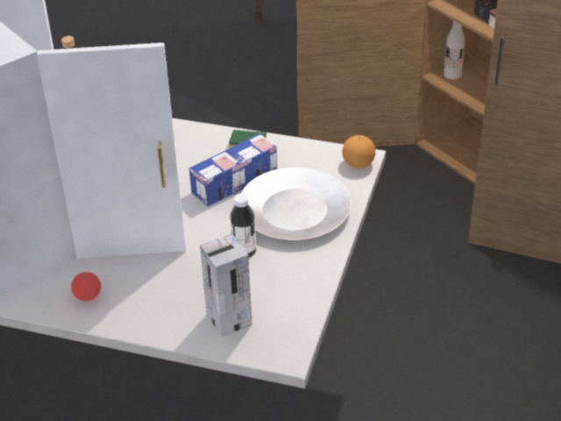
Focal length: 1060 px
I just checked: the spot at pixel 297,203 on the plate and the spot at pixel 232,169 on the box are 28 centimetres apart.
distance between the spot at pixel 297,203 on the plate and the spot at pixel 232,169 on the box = 28 centimetres
